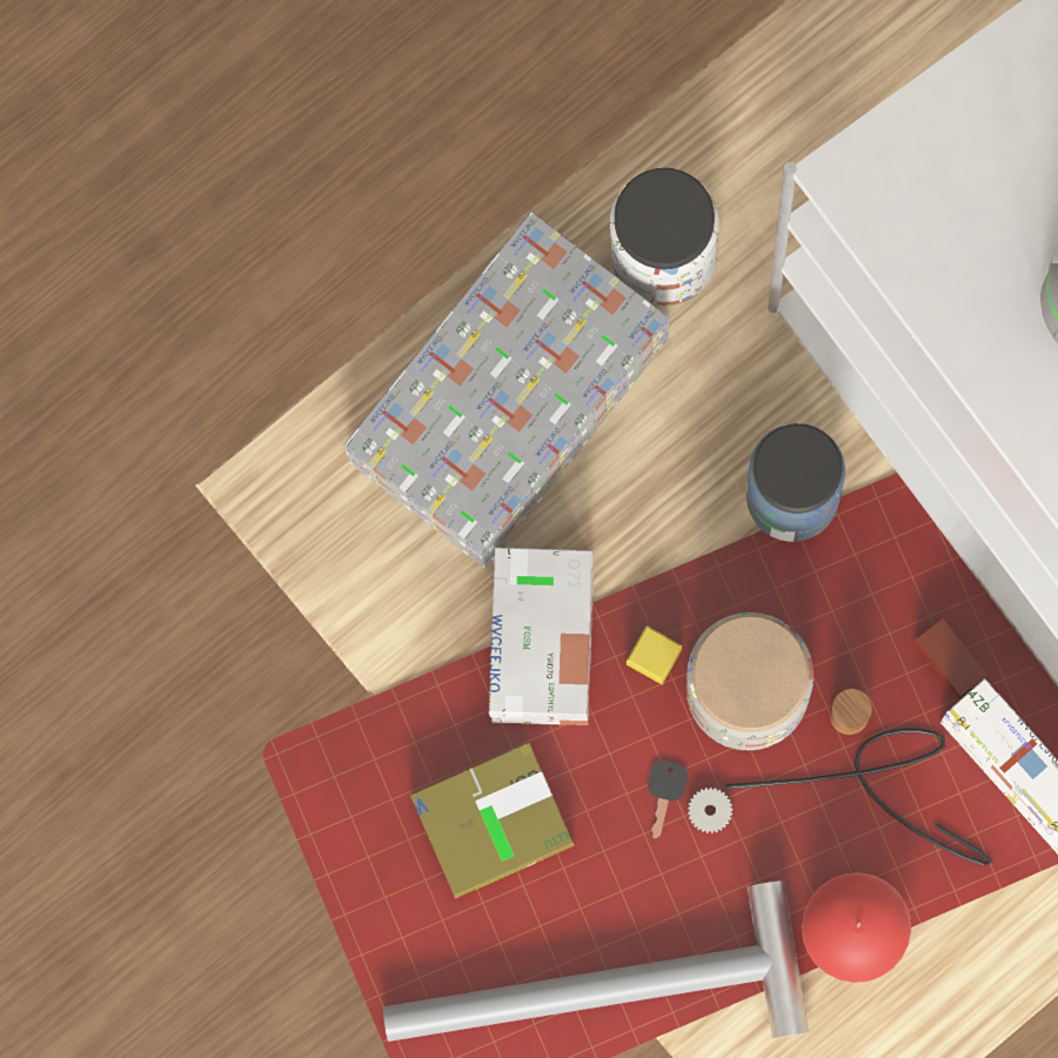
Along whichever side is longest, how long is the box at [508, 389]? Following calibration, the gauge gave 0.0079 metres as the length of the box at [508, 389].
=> That 0.0079 metres doesn't fit this picture. I'd estimate 0.22 metres.
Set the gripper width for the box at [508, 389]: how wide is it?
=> 0.13 metres
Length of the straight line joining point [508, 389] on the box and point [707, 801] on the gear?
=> 0.33 metres
